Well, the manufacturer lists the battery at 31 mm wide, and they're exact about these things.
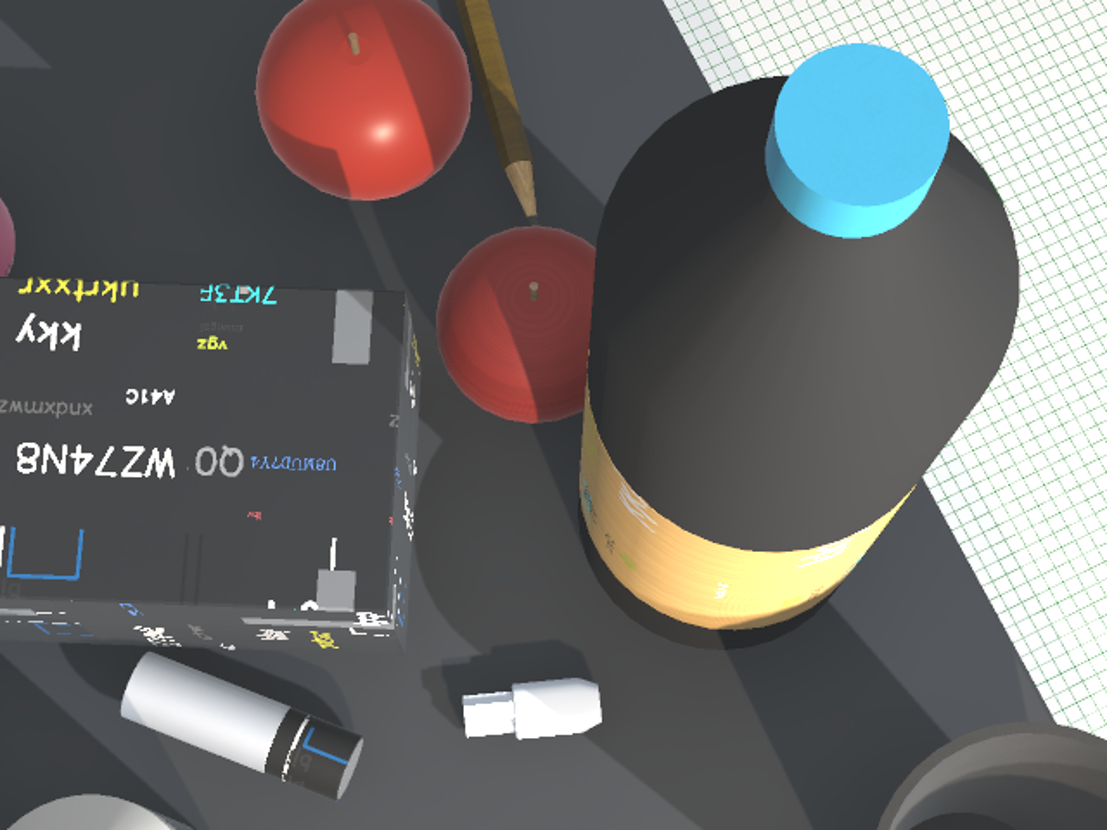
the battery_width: 31 mm
